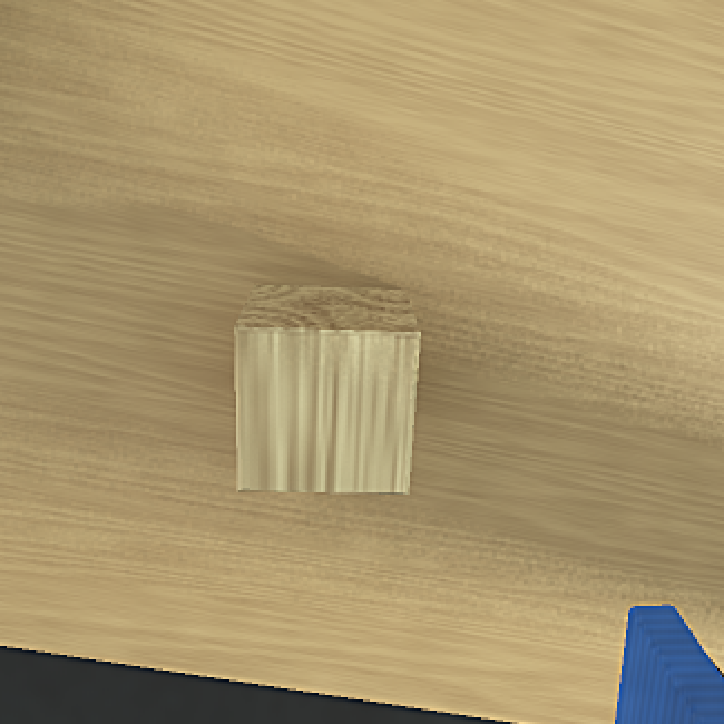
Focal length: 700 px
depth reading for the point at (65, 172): 9in
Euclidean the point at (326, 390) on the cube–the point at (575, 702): 8in
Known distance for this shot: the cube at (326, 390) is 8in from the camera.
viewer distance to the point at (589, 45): 9in
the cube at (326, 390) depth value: 8in
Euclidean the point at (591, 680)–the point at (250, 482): 8in
